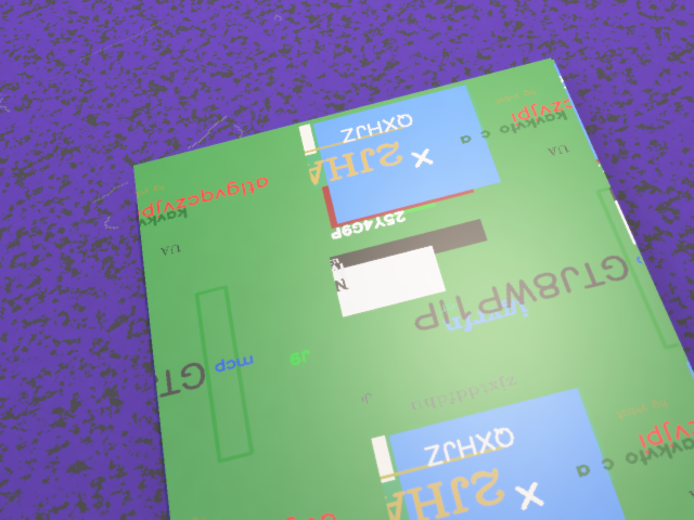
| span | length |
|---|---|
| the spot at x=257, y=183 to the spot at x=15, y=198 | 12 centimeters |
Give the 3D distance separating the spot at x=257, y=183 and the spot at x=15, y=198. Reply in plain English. Between the spot at x=257, y=183 and the spot at x=15, y=198, the distance is 12 centimeters.
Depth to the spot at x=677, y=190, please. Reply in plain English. The spot at x=677, y=190 has a depth from the camera of 51.6 centimeters.
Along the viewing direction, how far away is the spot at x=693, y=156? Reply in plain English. The camera is separated from the spot at x=693, y=156 by 52.6 centimeters.
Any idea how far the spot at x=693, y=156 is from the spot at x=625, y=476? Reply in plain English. The vector from the spot at x=693, y=156 to the spot at x=625, y=476 has a length of 16.1 centimeters.
